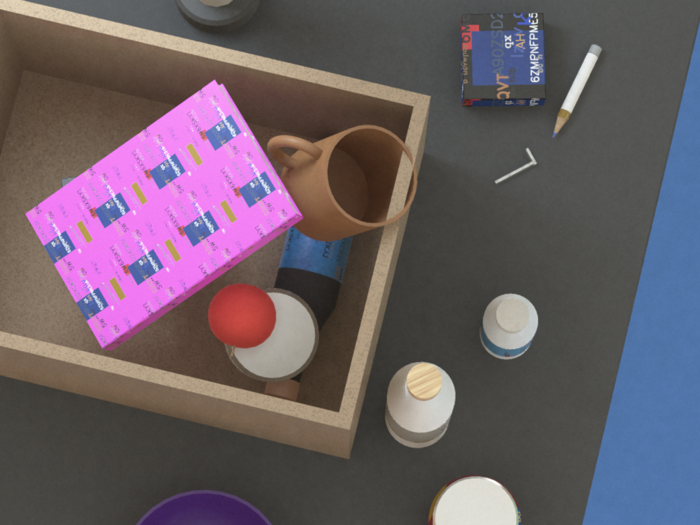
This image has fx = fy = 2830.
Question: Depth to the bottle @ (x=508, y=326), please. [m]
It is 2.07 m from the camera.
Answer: You said it's 2.07 m.

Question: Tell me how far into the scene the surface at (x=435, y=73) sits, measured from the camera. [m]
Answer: That's 2.19 m.

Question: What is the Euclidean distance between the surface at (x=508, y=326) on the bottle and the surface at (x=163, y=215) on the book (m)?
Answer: 0.27 m

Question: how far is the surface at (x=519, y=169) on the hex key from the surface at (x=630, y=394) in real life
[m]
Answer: Straight line: 0.71 m.

